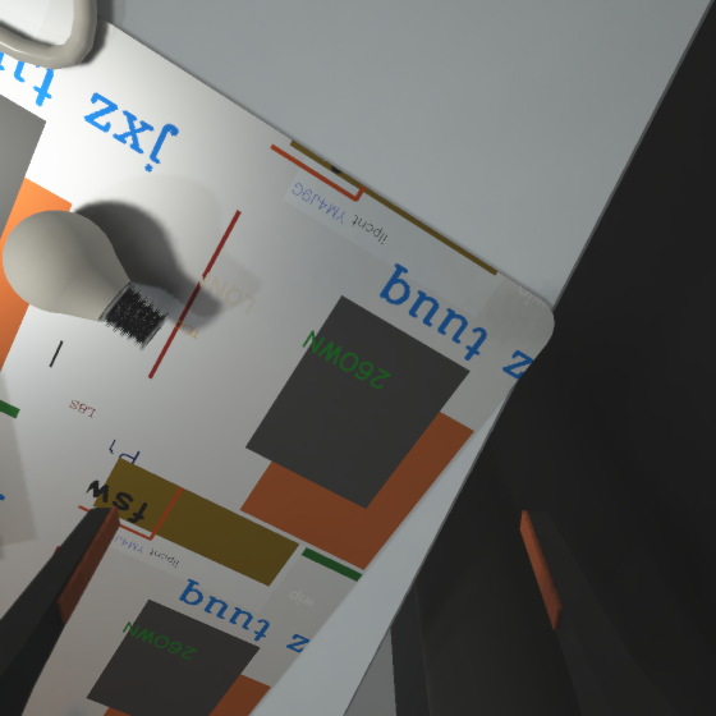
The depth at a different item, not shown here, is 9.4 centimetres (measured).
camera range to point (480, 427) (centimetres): 24.4
